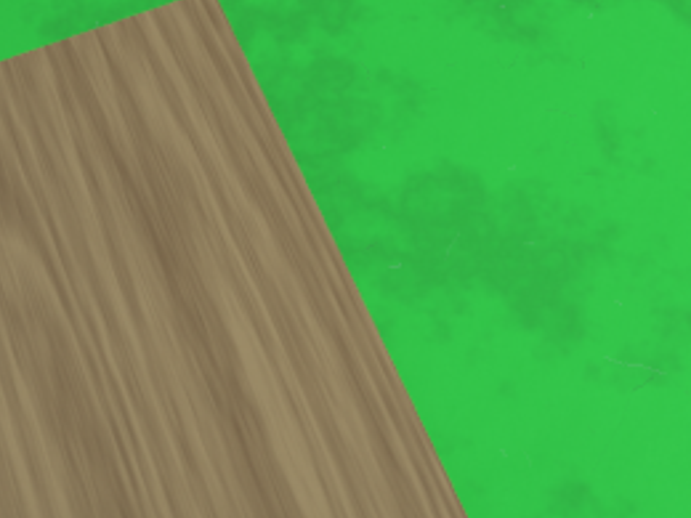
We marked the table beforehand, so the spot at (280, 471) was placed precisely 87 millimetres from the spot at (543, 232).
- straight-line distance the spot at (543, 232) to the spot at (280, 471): 87 millimetres.
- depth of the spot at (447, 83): 261 millimetres.
